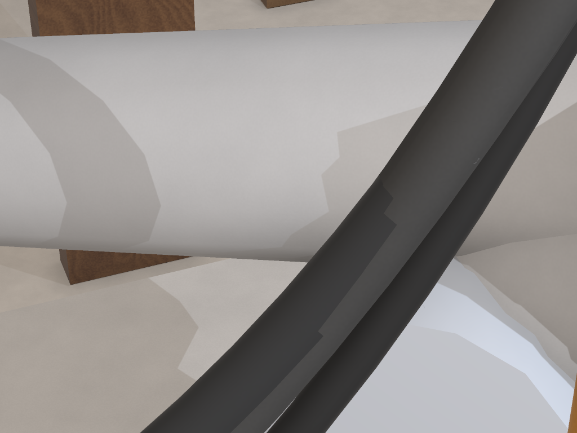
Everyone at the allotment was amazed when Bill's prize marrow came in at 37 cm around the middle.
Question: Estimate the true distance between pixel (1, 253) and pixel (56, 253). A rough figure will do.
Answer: about 8 cm

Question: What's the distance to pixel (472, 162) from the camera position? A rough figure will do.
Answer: about 25 cm

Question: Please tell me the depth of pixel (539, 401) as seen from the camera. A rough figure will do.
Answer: about 41 cm

